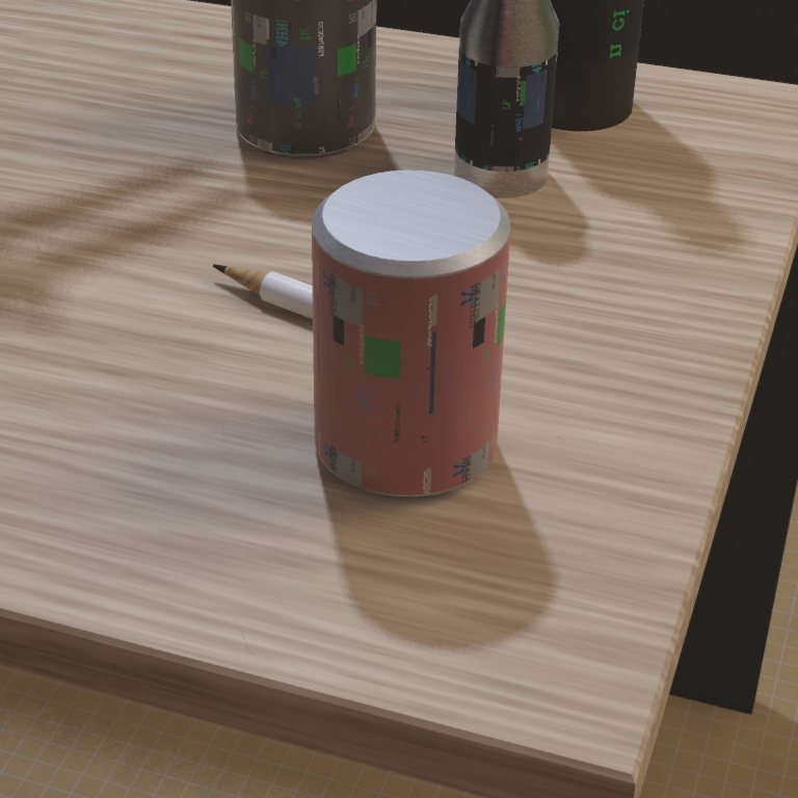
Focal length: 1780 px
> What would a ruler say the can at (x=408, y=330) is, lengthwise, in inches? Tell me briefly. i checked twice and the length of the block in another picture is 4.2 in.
Estimated 5 in.
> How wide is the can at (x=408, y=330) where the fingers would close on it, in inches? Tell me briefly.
Just about 2.8 in.
